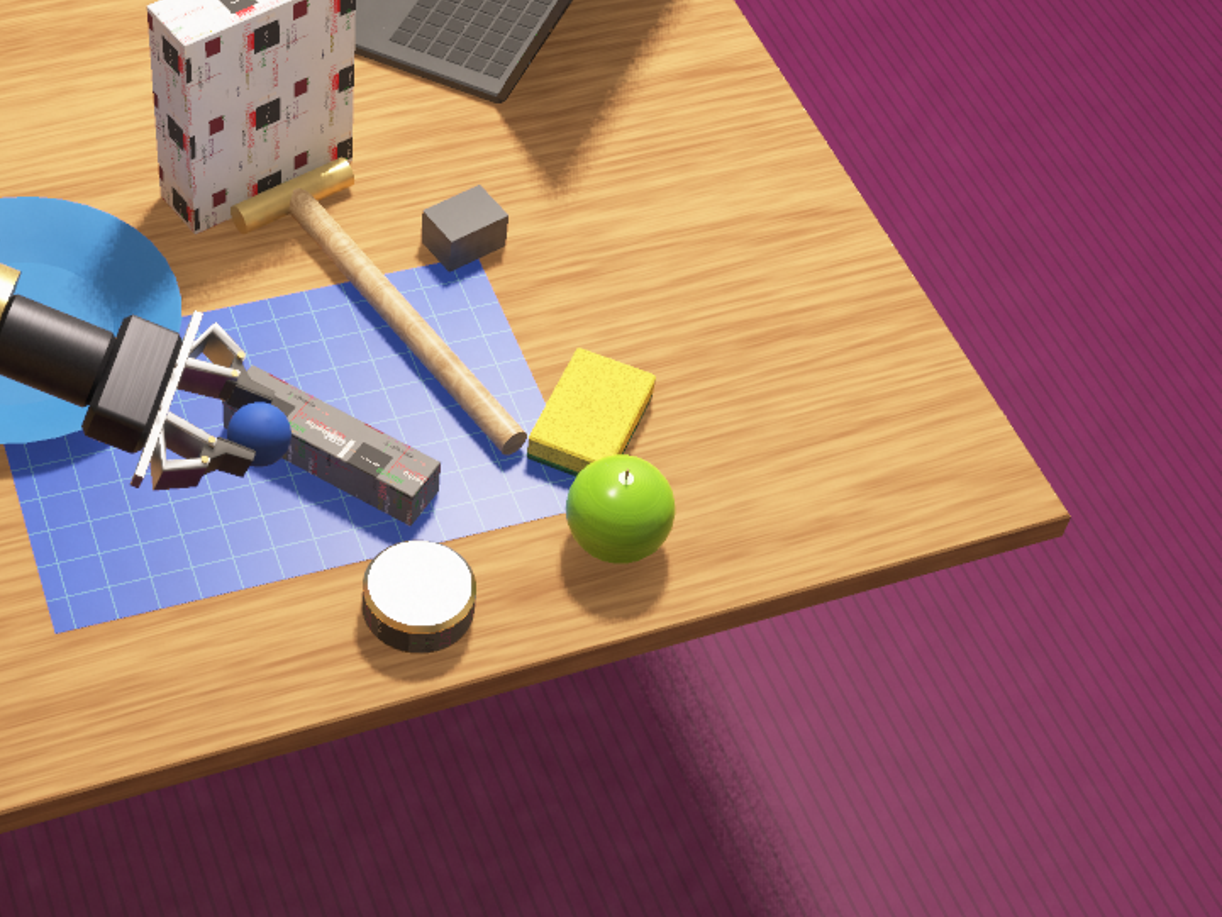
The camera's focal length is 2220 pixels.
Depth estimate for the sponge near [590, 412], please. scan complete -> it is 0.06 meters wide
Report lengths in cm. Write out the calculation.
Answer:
Actual size ≈ 6.0 cm (given)
Endpoints: (551, 397), (630, 437)
Apparent size = √((630 - 551)² + (437 - 397)²) = 89 px
Depth = focal length · actual size / apparent size = 2220 · 6.0 / 89 = 149.7 cm
